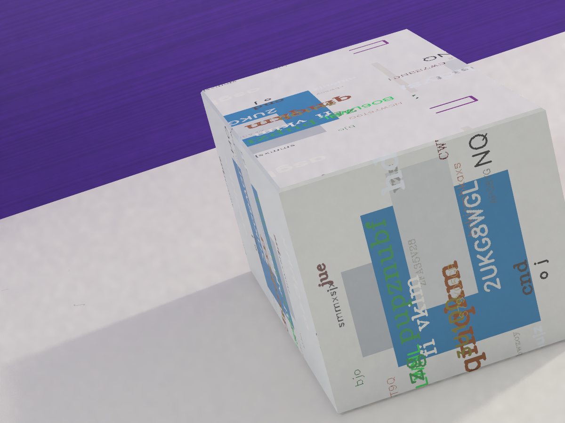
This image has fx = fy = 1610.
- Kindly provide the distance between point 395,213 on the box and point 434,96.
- 5 centimetres
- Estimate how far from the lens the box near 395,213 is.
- 40.6 centimetres
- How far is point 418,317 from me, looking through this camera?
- 41.5 centimetres
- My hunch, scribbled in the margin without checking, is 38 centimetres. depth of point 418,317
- 41.5 centimetres
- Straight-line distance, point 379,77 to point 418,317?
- 9 centimetres
